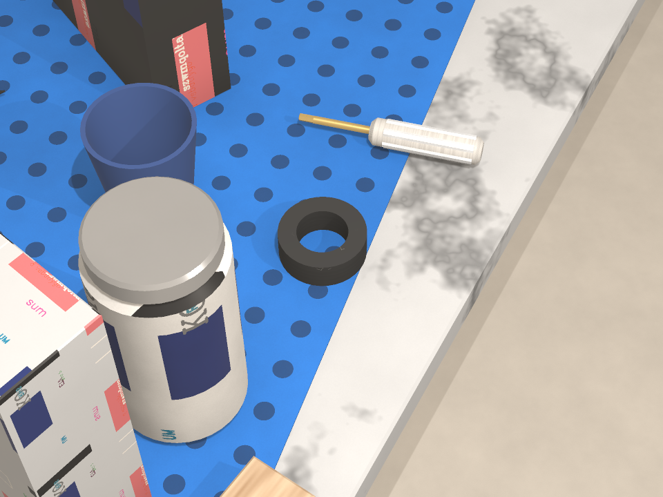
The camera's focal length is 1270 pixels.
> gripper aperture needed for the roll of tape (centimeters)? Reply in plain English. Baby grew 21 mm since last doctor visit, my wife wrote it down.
Looks like 5.3 cm.
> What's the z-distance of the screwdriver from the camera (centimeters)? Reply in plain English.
About 82.4 cm.
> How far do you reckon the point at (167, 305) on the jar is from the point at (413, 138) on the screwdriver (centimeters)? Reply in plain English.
Close to 27.3 cm.
